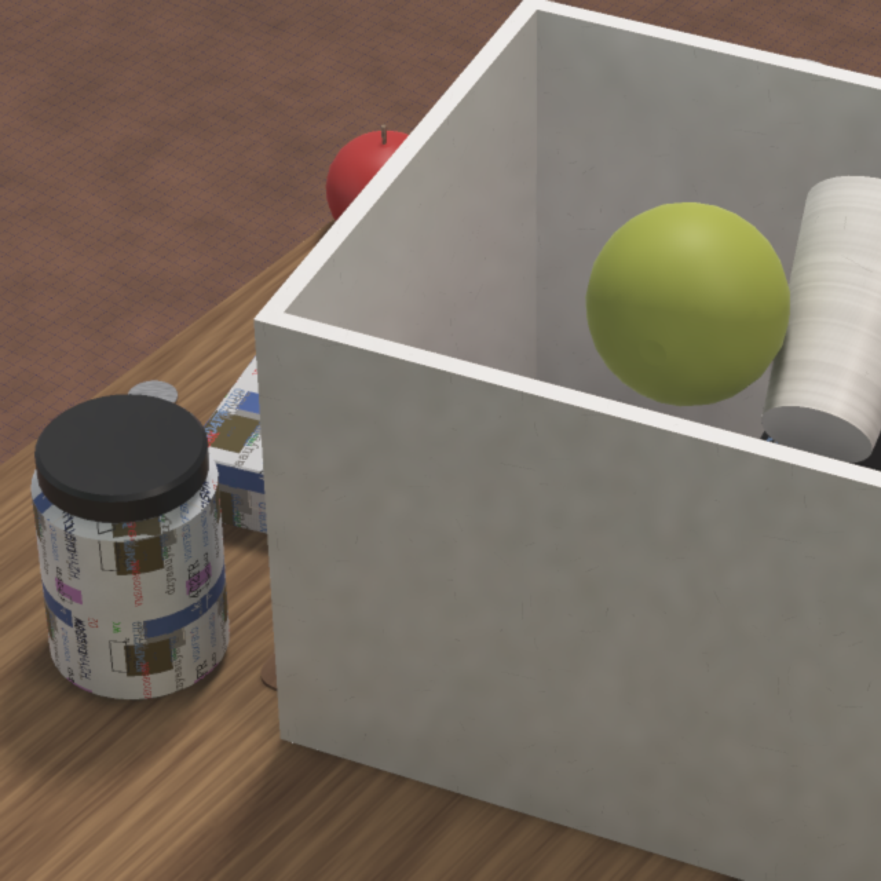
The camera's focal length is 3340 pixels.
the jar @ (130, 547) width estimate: 0.08 m
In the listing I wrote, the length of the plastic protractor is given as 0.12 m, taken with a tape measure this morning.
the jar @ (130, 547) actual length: 0.13 m
